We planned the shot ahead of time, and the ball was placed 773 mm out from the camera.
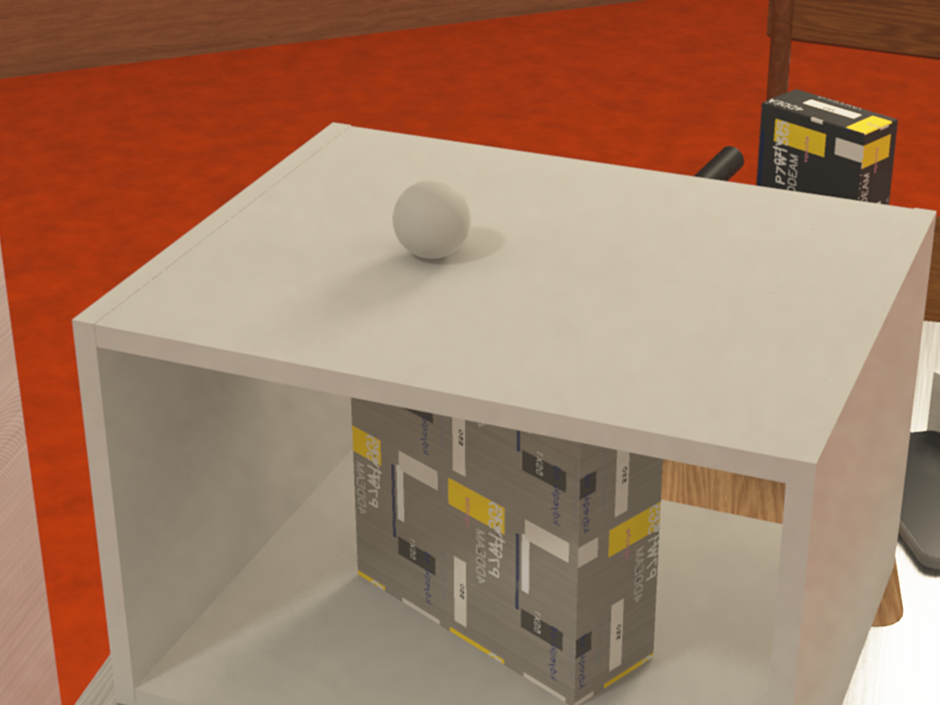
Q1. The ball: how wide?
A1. 32 mm.

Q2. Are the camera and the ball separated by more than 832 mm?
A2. No.

